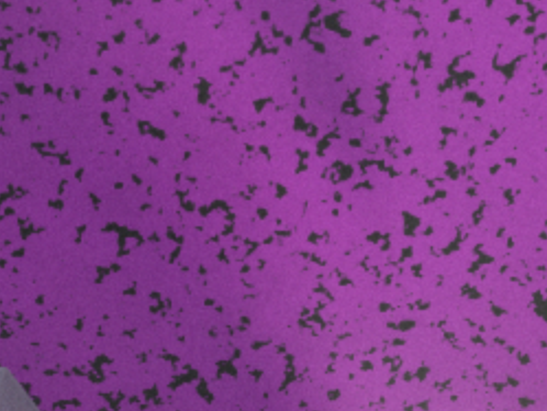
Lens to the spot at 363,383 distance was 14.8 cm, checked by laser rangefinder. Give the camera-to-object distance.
14.8 cm.
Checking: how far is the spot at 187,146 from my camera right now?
13 cm.
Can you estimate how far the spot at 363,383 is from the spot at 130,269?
4.2 cm.
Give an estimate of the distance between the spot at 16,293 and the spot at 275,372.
4.3 cm.
